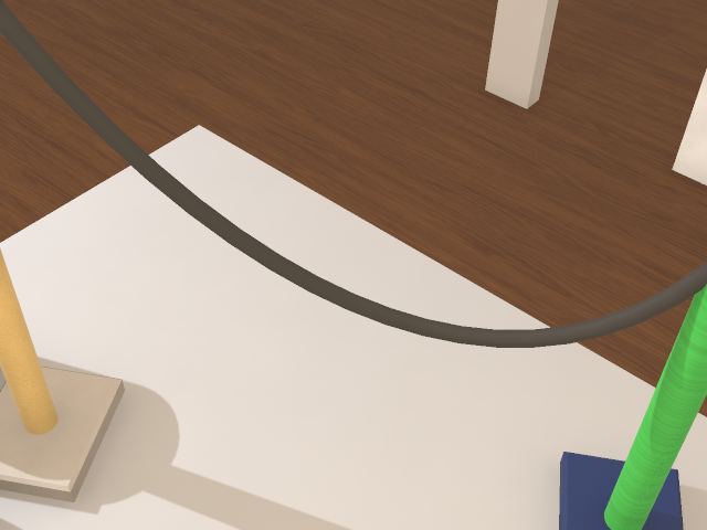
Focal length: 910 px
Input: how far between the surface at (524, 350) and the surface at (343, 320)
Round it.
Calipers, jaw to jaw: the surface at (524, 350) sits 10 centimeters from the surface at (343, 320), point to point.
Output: 10 centimeters.
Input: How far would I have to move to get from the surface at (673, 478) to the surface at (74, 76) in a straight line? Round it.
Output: 150 centimeters.
